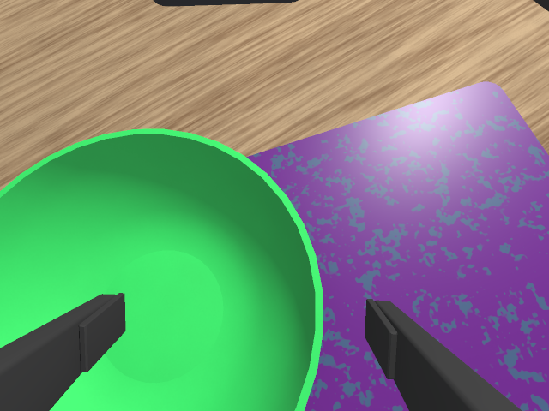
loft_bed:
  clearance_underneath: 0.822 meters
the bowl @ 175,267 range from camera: 0.193 meters
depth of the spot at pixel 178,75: 0.245 meters
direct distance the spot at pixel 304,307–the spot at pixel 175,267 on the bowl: 0.082 meters
